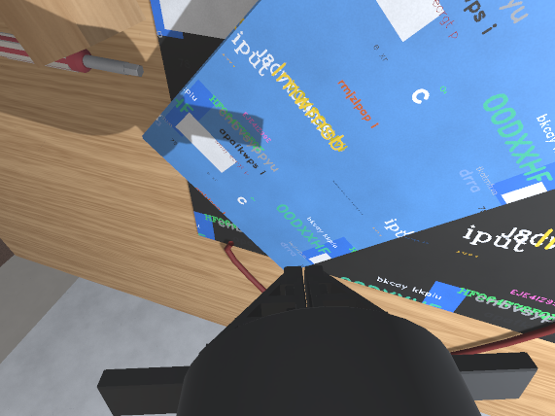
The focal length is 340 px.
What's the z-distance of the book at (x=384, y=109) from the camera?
It's roughly 0.165 meters from the lens.
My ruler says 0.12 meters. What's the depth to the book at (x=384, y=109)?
That's 0.12 meters.
